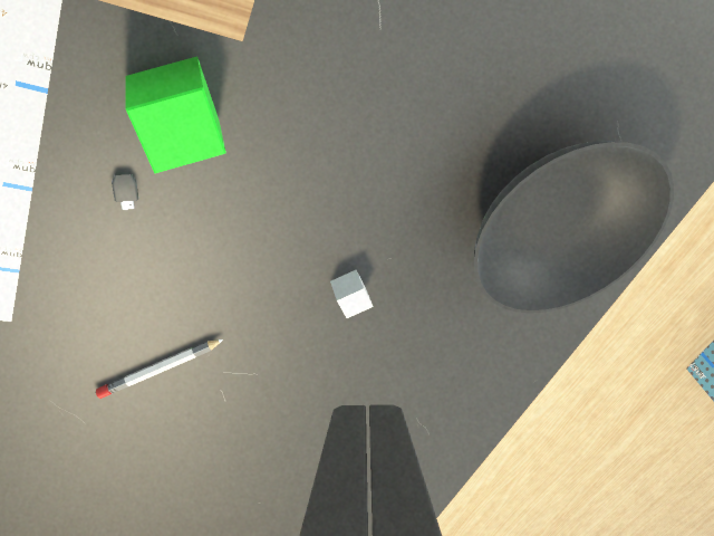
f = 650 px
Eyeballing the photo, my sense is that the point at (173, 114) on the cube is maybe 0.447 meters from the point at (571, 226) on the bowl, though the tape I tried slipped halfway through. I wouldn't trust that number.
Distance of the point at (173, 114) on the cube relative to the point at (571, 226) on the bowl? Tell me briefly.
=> Roughly 0.345 meters.
